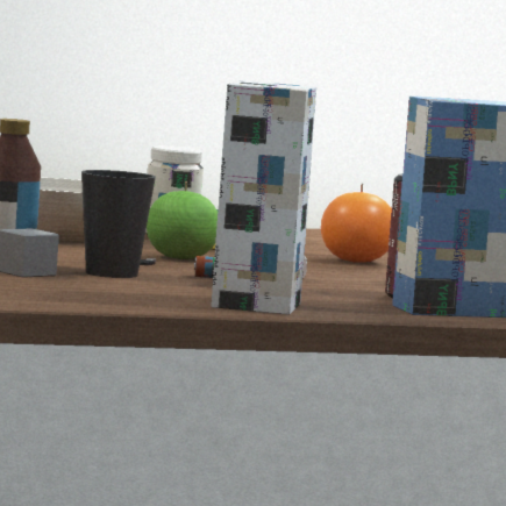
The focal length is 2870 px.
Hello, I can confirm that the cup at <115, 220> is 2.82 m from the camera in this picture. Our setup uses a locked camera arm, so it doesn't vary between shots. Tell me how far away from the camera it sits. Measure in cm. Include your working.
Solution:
Distance ≈ 282.0 cm (from the question)
So the depth is 282.0 cm.
